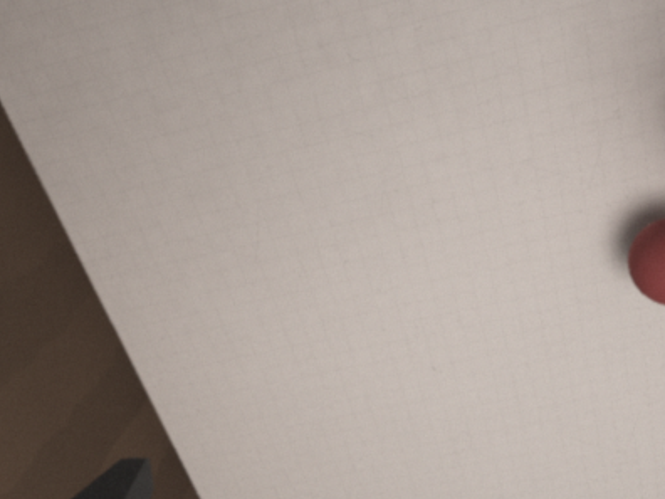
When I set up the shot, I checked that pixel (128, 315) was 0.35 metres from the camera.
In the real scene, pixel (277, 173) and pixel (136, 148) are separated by 0.07 metres, point to point.
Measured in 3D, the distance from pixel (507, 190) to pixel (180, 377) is 0.21 metres.
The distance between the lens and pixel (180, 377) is 0.36 metres.
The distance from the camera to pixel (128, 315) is 0.35 metres.
